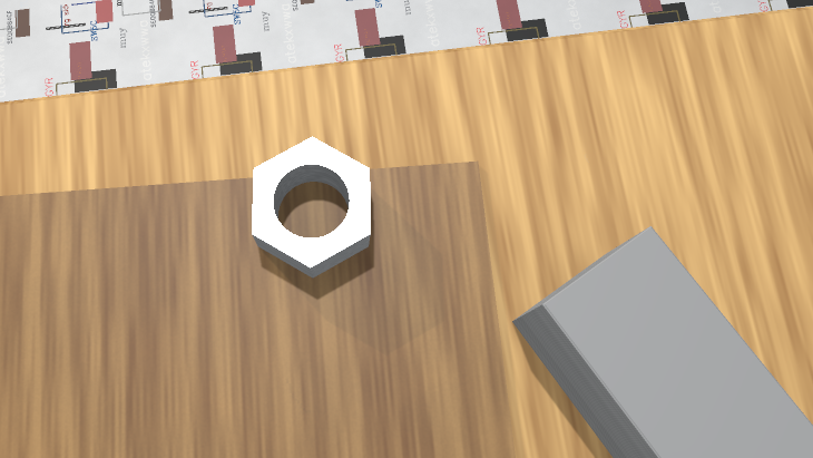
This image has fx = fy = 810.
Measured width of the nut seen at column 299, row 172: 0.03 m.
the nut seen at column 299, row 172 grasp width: 0.03 m
